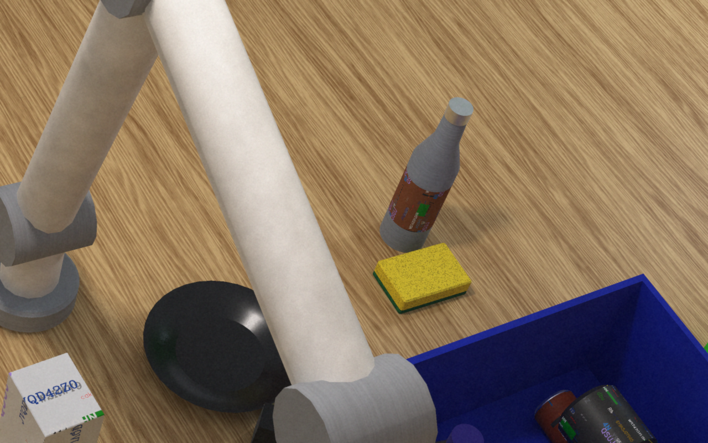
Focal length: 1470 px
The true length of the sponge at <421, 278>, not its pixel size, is 11 cm.
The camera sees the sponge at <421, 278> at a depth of 179 cm.
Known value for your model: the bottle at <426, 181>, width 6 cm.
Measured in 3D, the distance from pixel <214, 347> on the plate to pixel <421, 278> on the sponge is 29 cm.
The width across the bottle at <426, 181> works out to 6 cm.
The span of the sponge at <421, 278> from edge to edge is 7 cm.
